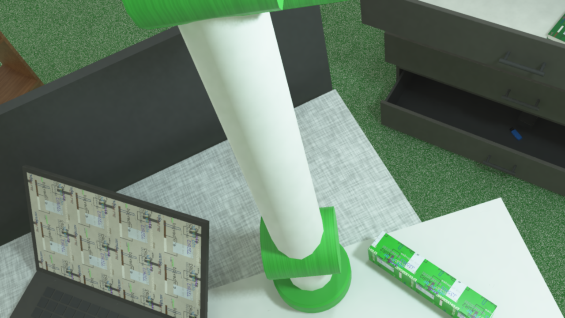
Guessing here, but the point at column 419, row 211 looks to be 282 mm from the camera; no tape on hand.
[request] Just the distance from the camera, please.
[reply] 1972 mm.
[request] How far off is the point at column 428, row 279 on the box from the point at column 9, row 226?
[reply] 786 mm.
